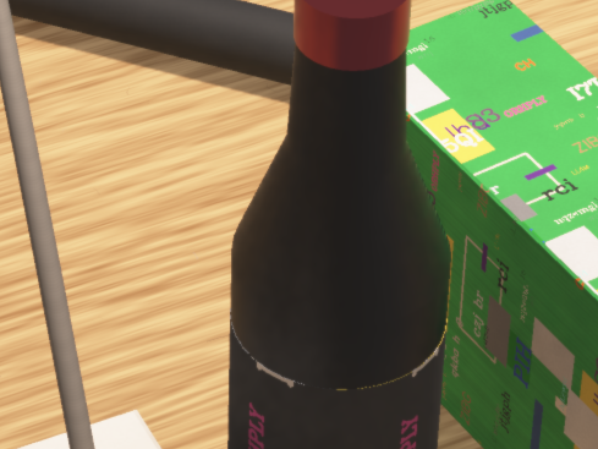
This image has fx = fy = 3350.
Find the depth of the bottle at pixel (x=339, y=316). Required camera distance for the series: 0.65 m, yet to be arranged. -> 0.892 m.
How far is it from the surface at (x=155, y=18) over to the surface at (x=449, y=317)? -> 0.196 m.
